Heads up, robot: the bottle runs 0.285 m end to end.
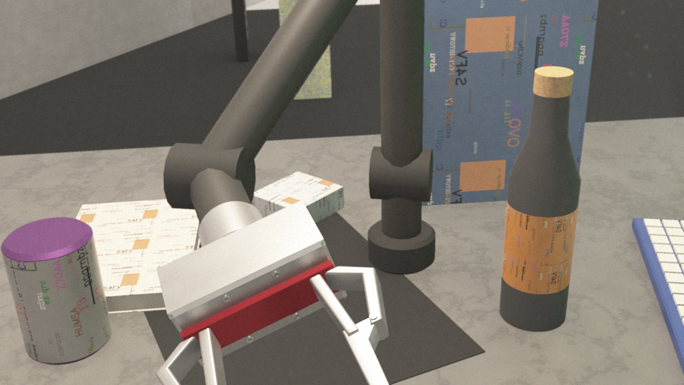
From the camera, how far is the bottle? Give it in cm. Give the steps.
Physical size ≈ 28.5 cm, as given
Endpoints: (529, 330), (556, 66)
Size in the image = √((556 − 529)² + (330 − 66)²) = 265 px
Focal length ≈ 770 px
Depth = focal length × physical size ÷ size in the image = 770 × 28.5 ÷ 265 = 82.8 cm
